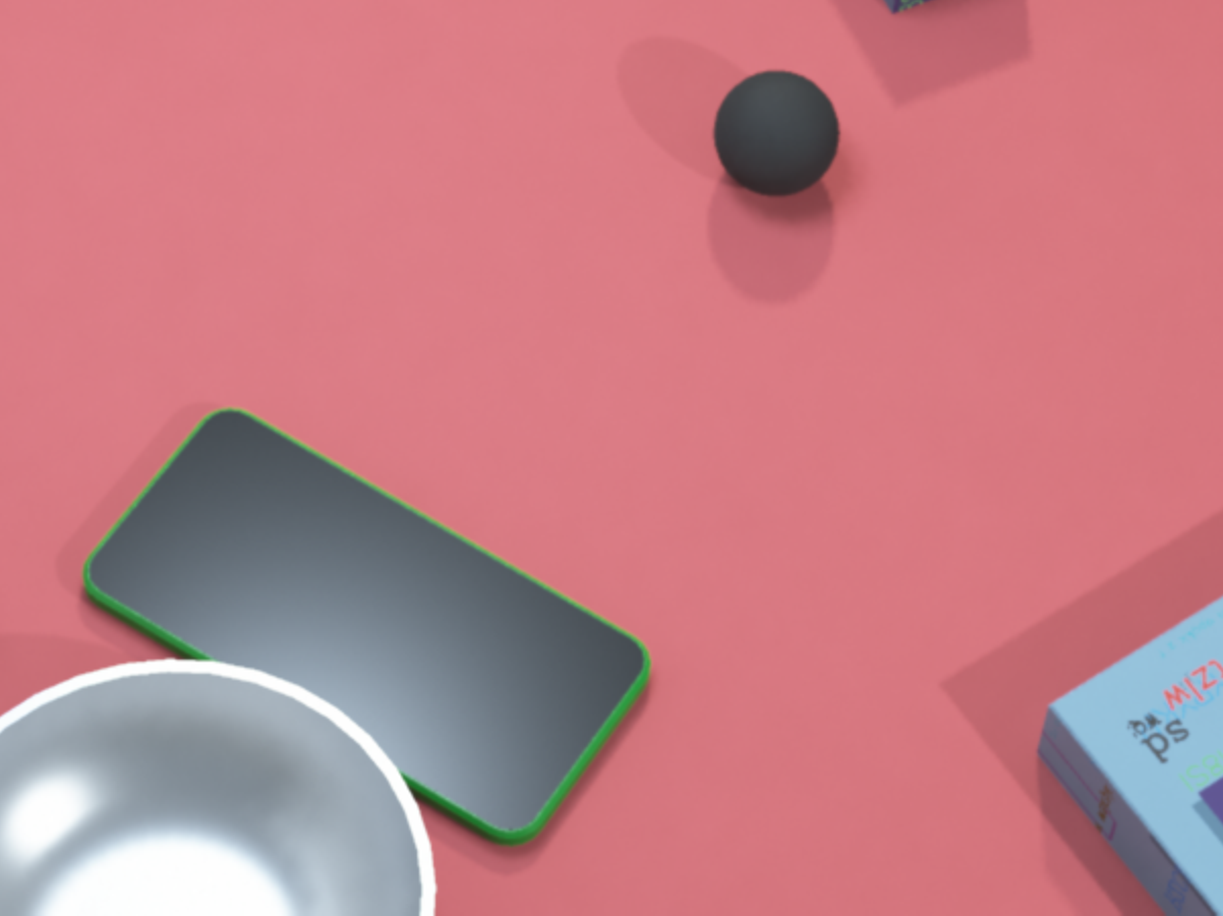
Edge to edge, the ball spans 0.04 m.
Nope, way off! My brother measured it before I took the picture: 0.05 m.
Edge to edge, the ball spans 0.05 m.
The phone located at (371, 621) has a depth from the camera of 1.67 m.
